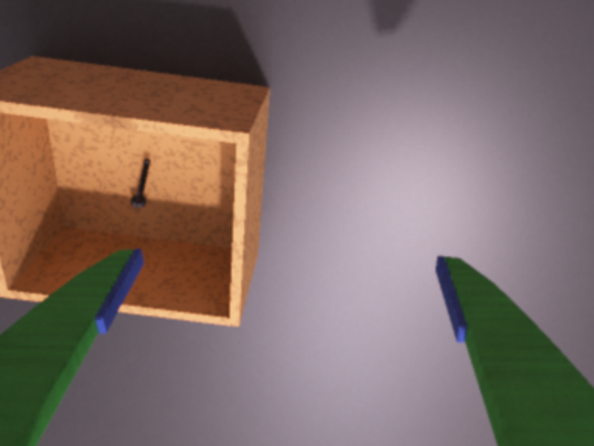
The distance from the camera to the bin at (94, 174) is 240 millimetres.
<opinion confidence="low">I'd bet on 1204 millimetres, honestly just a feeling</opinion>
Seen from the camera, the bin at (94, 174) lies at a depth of 240 millimetres.
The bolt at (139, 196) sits 238 millimetres from the camera.
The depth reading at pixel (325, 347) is 292 millimetres.
